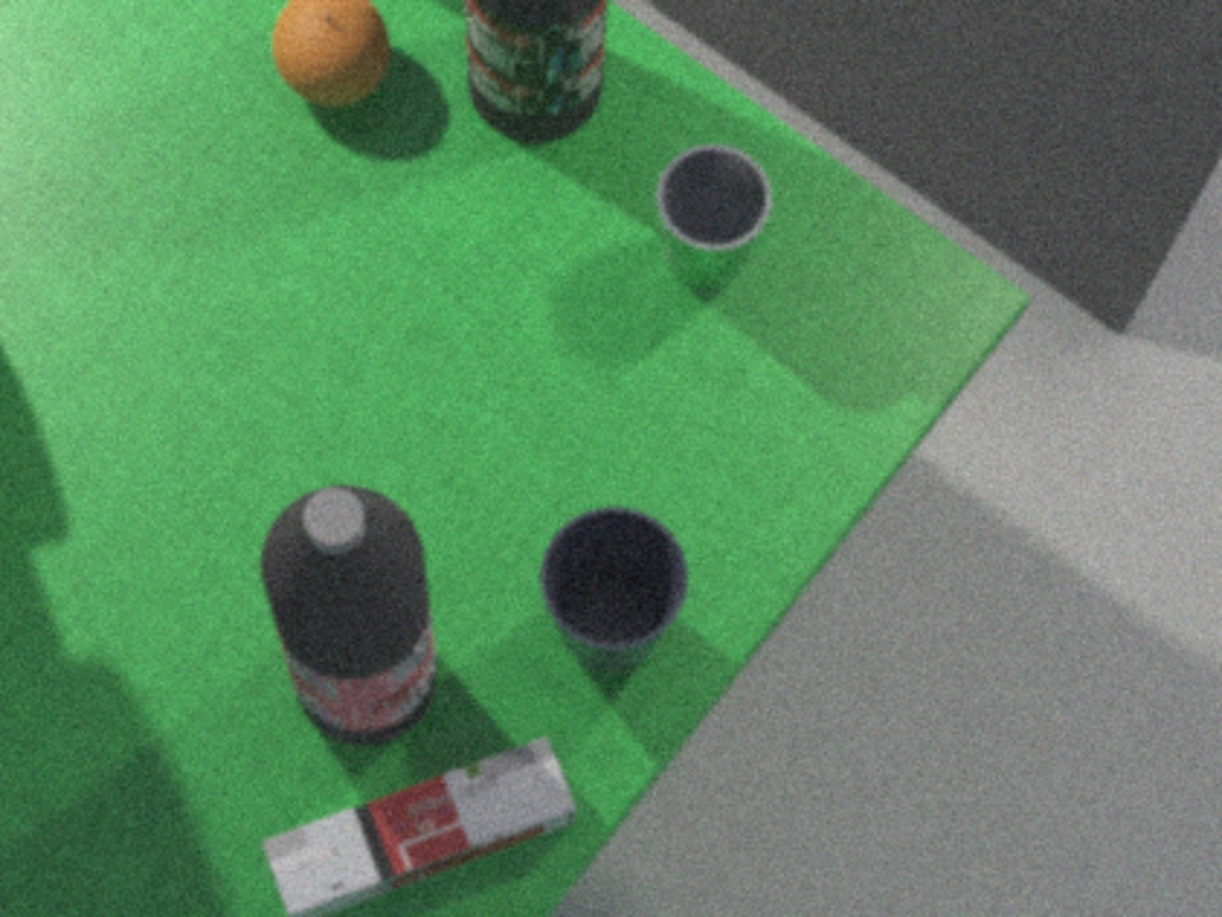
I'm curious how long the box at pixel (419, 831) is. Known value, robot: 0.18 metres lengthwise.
0.18 metres.
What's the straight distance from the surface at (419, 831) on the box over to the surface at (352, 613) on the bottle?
0.23 metres.
